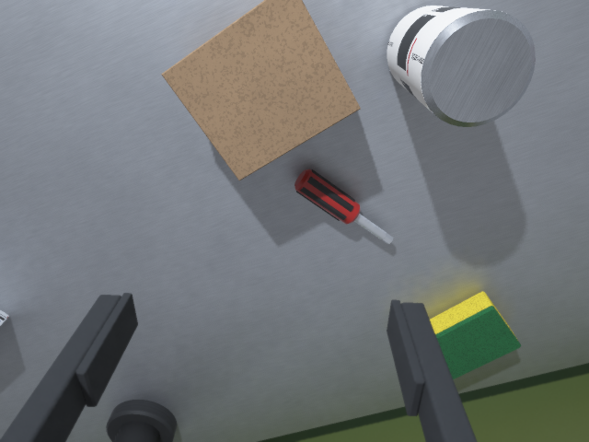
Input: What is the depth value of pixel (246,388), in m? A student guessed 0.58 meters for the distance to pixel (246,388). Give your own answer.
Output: 0.549
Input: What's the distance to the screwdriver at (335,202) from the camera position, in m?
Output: 0.396
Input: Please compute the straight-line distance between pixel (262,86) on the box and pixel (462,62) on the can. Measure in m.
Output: 0.134
